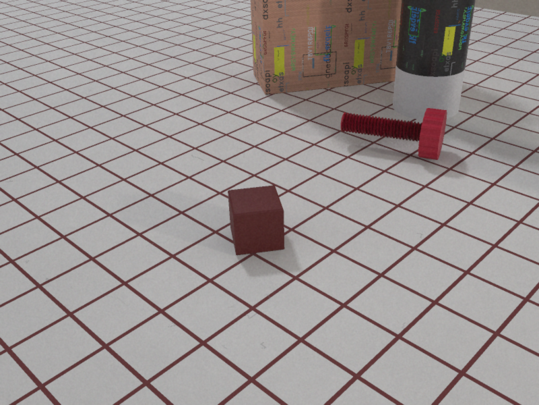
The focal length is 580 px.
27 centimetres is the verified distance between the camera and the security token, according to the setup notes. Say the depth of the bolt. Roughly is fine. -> About 45 centimetres.
